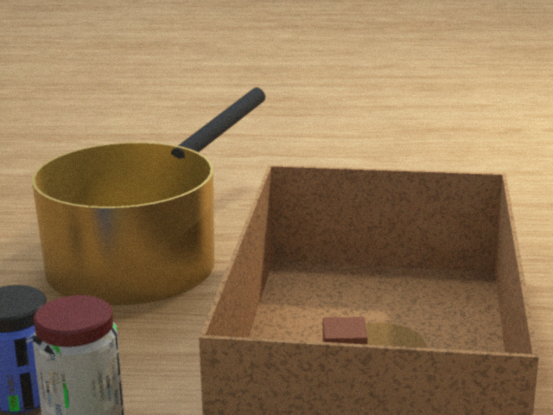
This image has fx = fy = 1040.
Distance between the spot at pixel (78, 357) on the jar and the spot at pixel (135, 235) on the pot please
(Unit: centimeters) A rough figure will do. 27
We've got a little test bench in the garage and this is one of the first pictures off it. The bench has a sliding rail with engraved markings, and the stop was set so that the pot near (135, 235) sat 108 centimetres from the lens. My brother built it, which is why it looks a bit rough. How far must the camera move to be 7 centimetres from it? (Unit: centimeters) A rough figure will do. 101
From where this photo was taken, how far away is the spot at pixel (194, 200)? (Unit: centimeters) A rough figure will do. 111
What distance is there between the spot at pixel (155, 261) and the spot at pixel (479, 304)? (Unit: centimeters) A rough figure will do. 34
